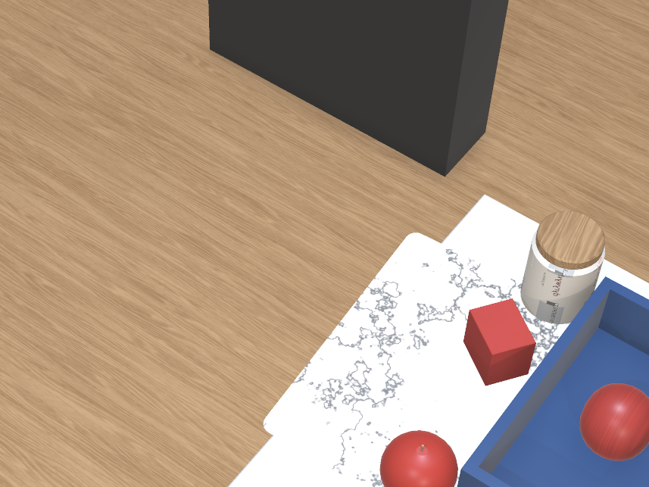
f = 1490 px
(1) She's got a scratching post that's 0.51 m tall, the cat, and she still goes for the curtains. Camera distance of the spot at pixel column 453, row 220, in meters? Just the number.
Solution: 2.91
